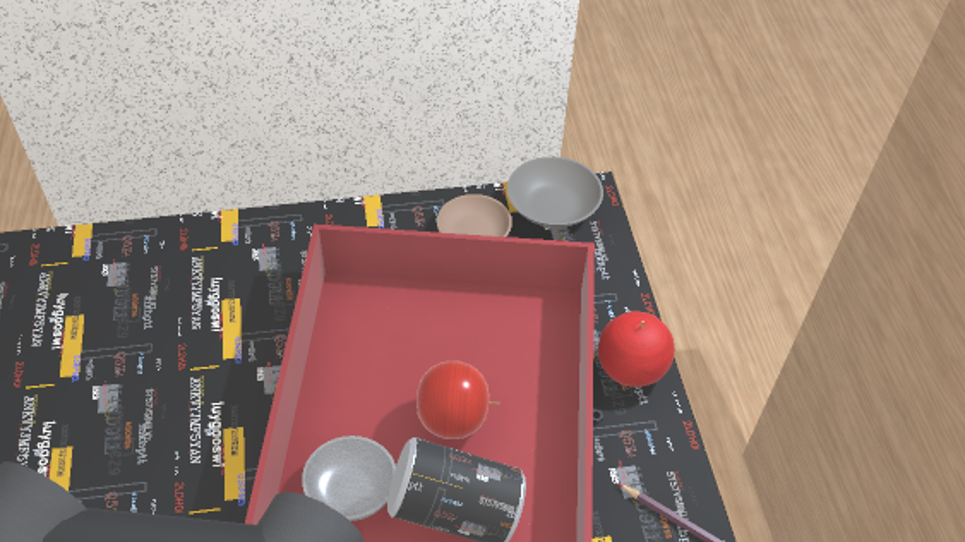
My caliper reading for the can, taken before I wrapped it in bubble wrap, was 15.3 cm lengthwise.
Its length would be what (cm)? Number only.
15.3
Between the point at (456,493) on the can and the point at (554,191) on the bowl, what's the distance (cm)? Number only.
63.5
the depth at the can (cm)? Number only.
119.1
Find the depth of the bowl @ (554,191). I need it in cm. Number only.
163.8
